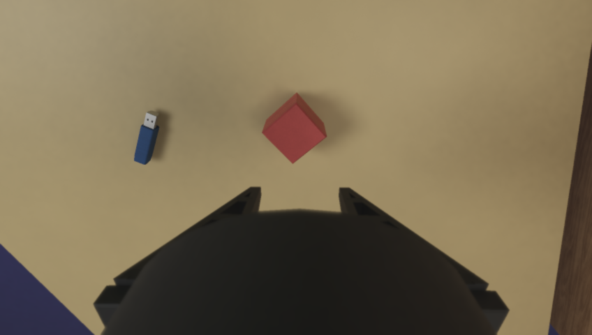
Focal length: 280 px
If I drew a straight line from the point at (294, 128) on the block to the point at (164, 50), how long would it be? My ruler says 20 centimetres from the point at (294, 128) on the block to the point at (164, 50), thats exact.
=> 20 centimetres
